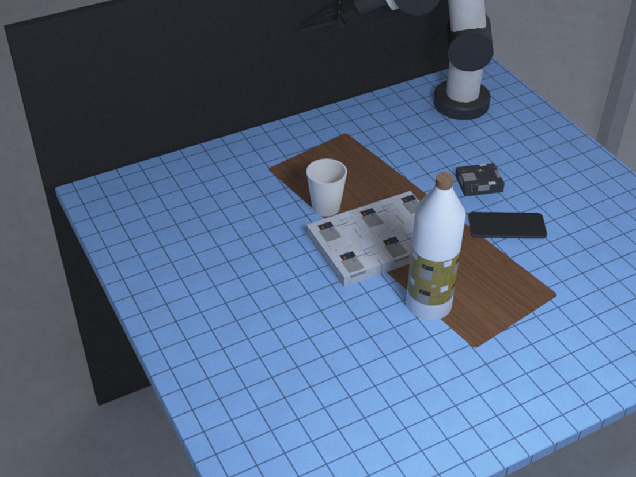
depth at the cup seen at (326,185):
191 cm
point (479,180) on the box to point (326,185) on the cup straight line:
36 cm
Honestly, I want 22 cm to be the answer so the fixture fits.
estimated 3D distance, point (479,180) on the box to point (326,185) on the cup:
36 cm
